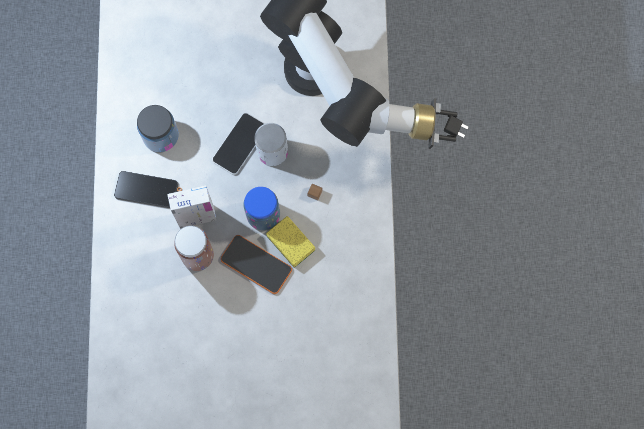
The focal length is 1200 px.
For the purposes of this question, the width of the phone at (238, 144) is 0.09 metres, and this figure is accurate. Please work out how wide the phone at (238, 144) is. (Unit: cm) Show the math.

Actual span = 9.0 cm, as given
So the width is 9.0 cm.
